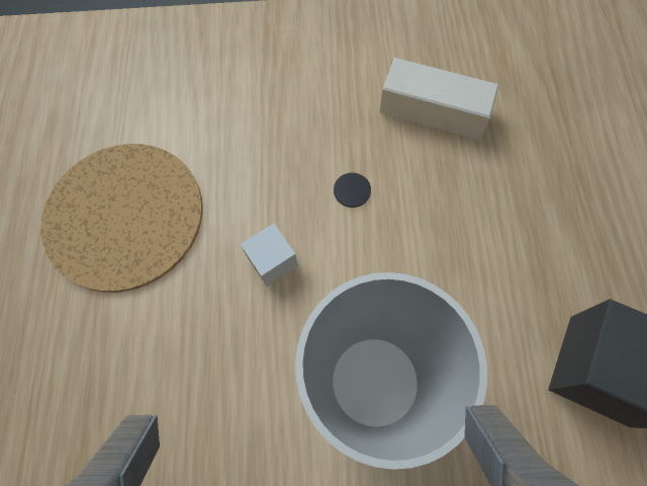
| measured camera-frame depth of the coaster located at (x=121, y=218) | 13 inches. |
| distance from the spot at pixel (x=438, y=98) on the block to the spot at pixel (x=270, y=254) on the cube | 6 inches. |
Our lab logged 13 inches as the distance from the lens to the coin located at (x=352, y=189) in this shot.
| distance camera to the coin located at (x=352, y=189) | 13 inches. |
